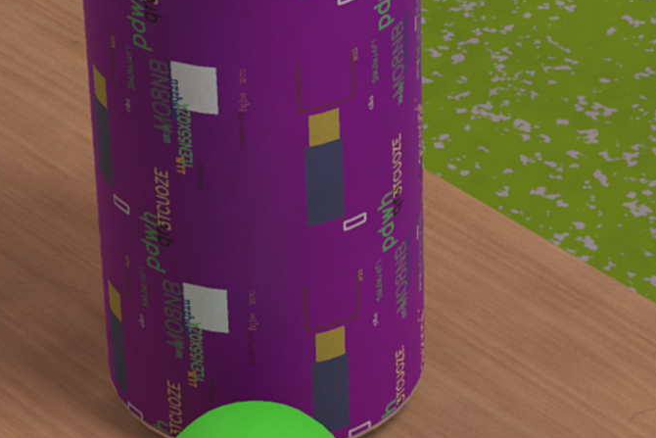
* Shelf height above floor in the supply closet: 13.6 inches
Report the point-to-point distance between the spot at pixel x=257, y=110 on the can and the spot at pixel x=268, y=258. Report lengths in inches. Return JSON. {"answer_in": 1.4}
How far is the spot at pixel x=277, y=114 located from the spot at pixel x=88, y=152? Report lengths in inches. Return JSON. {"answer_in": 6}
